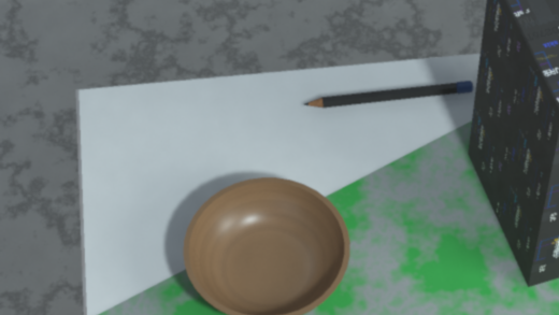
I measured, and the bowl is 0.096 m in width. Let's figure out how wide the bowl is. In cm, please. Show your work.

Real size = 9.6 cm, as given
There's nothing to calculate: the width is 9.6 cm.
